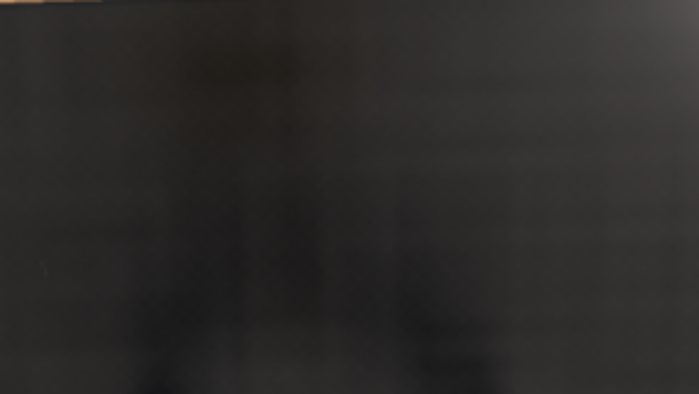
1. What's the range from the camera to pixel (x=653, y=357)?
10.5 centimetres.
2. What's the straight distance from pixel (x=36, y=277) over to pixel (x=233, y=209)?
The distance is about 2.5 centimetres.
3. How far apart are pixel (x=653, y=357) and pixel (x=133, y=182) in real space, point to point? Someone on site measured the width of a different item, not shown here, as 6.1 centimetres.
They're about 6.7 centimetres apart.
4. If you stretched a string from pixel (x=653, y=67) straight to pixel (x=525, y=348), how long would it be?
roughly 3.7 centimetres
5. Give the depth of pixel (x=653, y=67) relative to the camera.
It's 10 centimetres away.
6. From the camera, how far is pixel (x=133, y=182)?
9.4 centimetres.
